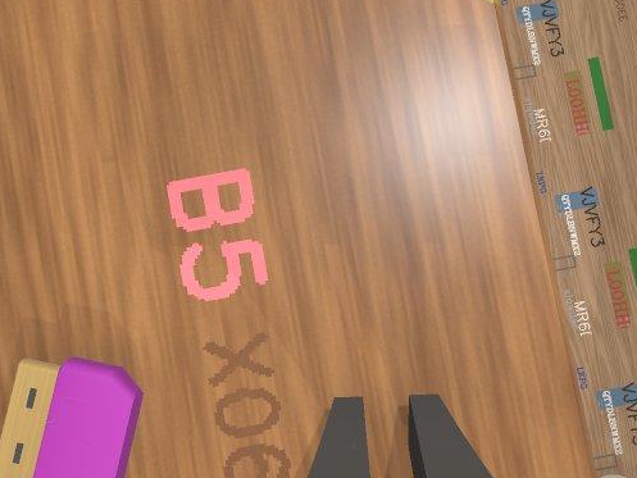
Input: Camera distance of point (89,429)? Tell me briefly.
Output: Roughly 15 cm.
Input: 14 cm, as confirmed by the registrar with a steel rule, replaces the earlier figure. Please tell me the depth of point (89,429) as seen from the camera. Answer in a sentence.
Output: The camera is 14 cm from point (89,429).
